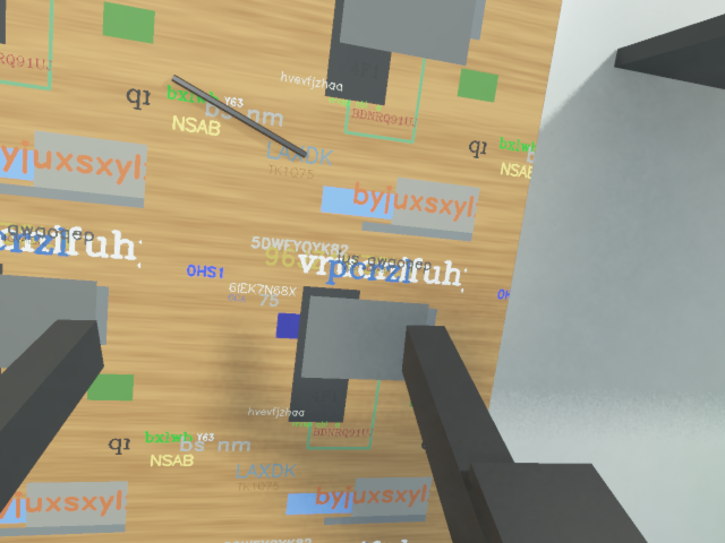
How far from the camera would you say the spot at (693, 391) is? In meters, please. about 1.53 meters
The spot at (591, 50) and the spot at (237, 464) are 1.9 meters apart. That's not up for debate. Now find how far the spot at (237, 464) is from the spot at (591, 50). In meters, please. 1.9 meters
